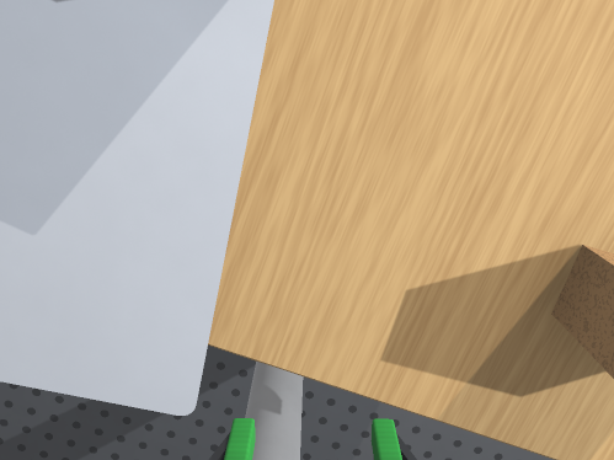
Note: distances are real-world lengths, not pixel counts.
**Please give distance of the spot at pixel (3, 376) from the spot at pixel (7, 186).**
11.2 cm

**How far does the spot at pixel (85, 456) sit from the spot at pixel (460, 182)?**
127.6 cm

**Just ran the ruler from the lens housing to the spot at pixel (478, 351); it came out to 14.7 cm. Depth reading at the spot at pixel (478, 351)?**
14.7 cm

